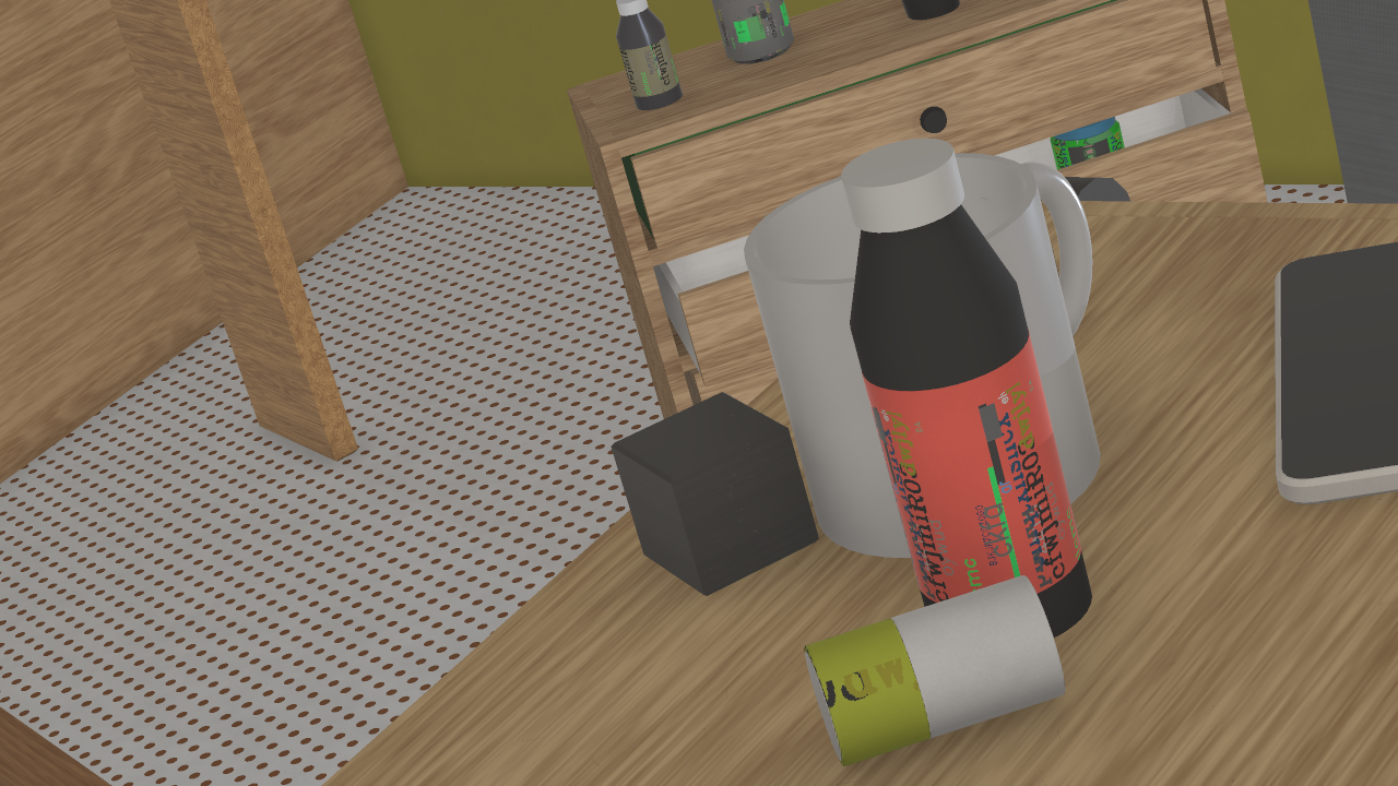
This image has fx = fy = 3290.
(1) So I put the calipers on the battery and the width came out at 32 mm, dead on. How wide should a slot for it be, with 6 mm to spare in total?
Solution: That comes to 38 mm.
